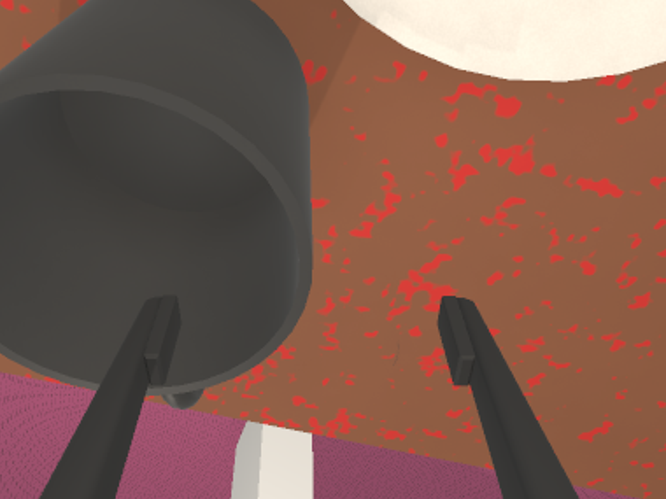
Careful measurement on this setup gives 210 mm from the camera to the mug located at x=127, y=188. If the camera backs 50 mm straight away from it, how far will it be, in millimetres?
260 mm
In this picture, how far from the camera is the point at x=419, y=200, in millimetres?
roughly 224 mm
